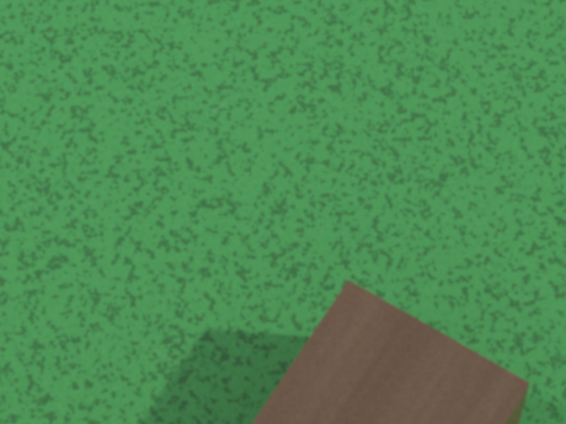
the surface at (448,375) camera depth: 421mm.
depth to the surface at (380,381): 421mm.
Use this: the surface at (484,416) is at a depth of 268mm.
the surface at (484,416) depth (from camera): 268mm.
